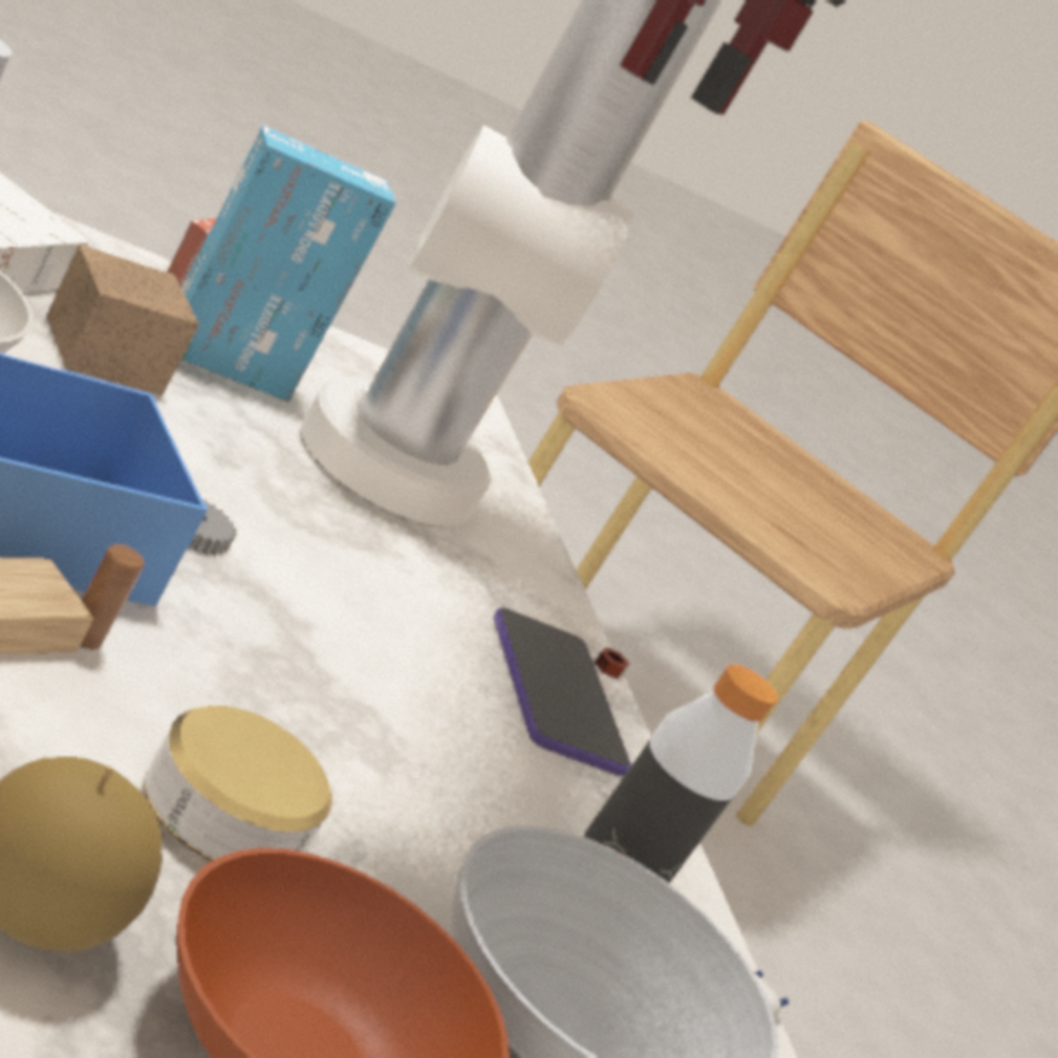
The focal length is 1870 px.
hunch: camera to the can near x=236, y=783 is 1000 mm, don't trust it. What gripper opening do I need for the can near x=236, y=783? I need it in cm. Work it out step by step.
Distance ≈ 85.6 cm
Endpoints: (159, 745), (317, 833)
Apparent span = sqrt((317 - 159)^2 + (833 - 745)^2) = 181 px
True span = distance * apparent span / focal length = 85.6 * 181 / 1870 = 8.3 cm
